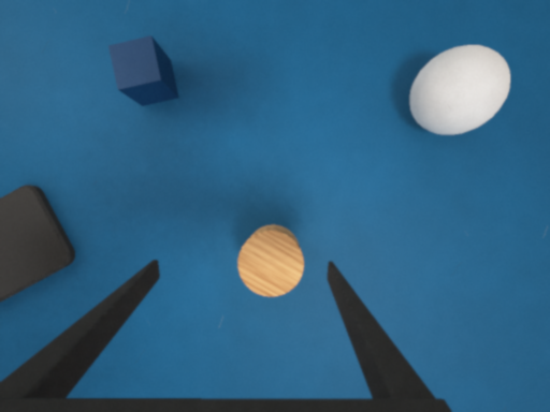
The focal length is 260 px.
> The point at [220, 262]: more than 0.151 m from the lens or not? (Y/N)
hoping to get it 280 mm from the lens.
Y
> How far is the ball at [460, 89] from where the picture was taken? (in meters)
around 0.156 m
